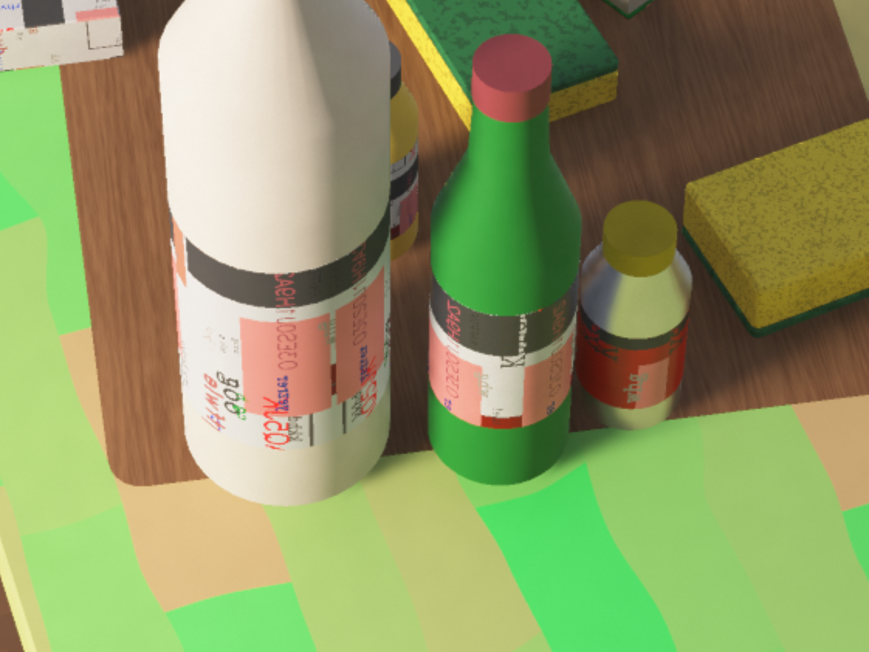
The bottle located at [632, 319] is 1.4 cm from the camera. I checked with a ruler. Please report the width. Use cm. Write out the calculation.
1.4 cm can't be right, so I'll go by the picture.
Distance from the camera: about 140.0 cm
Opposite edges: (579, 310), (687, 320)
Size in the image = sqrt((687 - 579)^2 + (320 - 310)^2) = 108 px
Focal length: about 3380 px
Real size = distance from the camera * size in the image / focal length = 140.0 * 108 / 3380 = 4.5 cm
